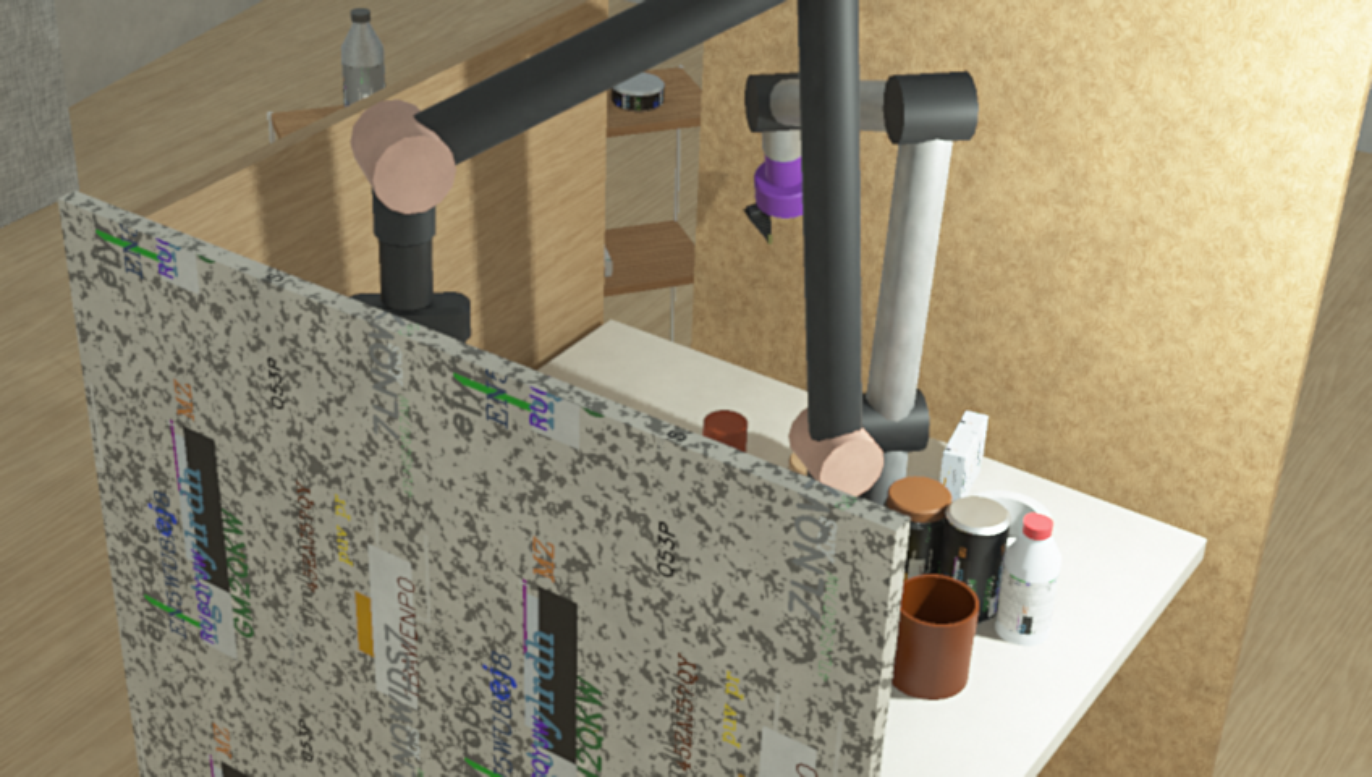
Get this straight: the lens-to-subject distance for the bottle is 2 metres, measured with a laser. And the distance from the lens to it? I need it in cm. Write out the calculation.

Depth = 200.0 cm (your figure)
No estimate is needed, so the answer is 200.0 cm.
